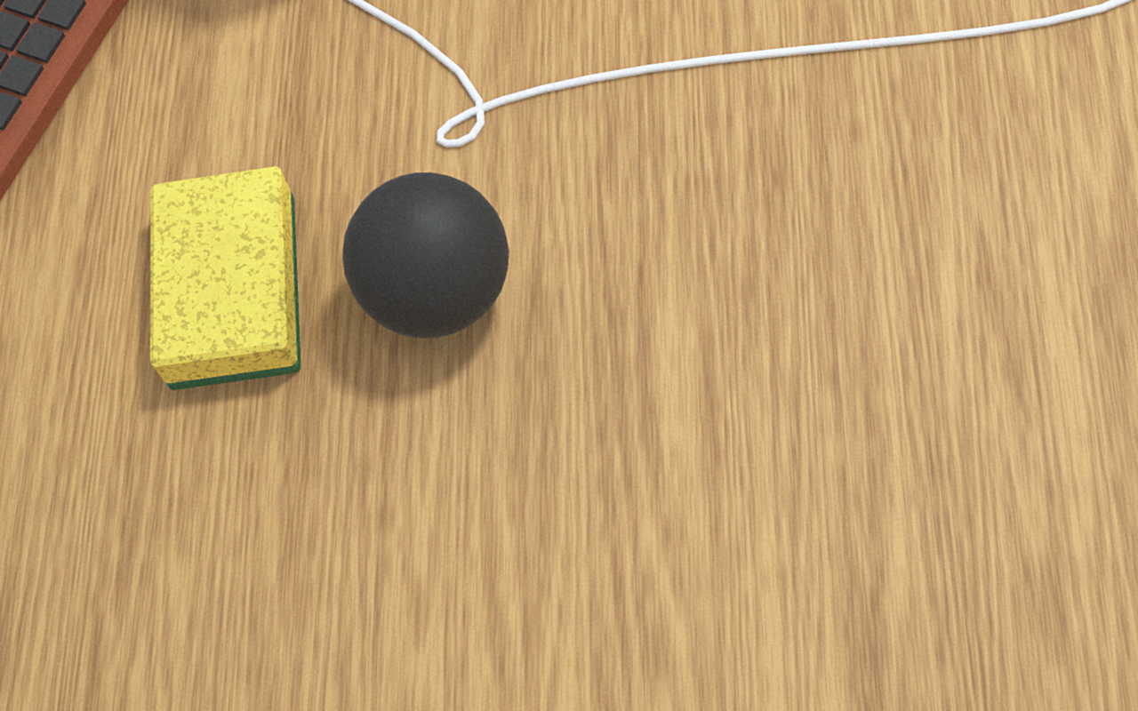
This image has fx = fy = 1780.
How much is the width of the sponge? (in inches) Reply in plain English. The true width of the sponge is 2.3 inches.
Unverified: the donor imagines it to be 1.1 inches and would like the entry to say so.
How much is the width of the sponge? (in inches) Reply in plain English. The width across the sponge works out to 2.3 inches.
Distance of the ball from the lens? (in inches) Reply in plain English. The ball has a depth from the camera of 26.9 inches.
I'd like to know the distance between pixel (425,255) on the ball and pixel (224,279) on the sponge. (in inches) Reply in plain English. The distance from pixel (425,255) on the ball to pixel (224,279) on the sponge is 3.9 inches.
